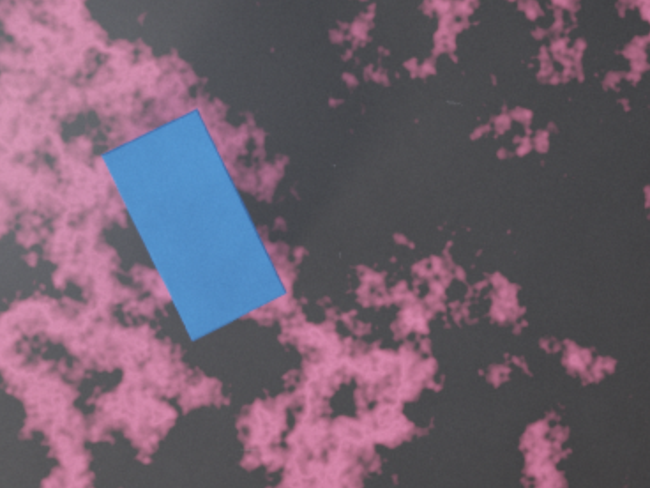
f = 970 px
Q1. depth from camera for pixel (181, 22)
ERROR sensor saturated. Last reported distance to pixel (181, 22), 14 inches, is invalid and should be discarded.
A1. Approx. 14.6 inches.

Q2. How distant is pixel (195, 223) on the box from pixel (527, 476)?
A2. Approx. 7 inches.

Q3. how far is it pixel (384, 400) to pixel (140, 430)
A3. Approx. 3.8 inches.

